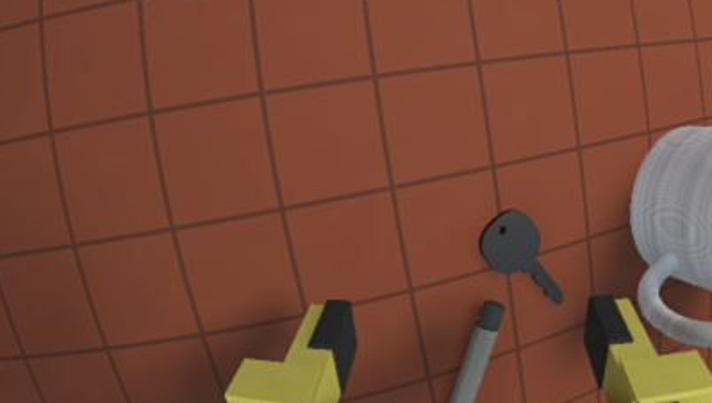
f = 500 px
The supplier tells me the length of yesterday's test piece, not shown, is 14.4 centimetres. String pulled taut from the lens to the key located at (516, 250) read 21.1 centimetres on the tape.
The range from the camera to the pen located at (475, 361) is 21 centimetres.
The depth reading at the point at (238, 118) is 18.7 centimetres.
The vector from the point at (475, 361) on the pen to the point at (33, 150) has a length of 20.6 centimetres.
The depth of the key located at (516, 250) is 21.1 centimetres.
